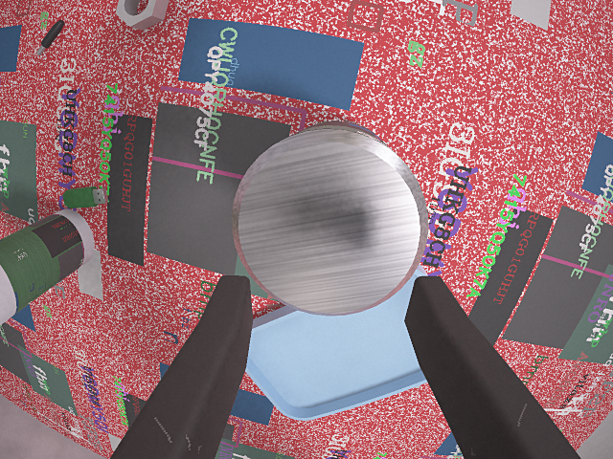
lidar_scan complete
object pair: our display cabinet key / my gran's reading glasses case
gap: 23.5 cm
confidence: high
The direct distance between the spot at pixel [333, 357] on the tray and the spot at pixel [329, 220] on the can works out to 18.6 cm.
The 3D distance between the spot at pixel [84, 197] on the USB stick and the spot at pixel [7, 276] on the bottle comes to 9.5 cm.
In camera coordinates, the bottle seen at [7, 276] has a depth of 17.3 cm.
